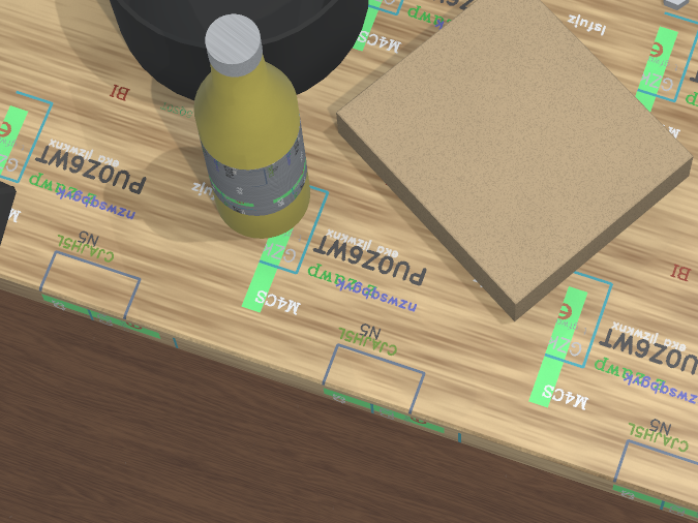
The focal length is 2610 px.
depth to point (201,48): 1.57 m
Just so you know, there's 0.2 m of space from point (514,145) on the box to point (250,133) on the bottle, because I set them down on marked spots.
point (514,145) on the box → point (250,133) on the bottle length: 0.2 m
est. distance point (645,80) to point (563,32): 0.07 m
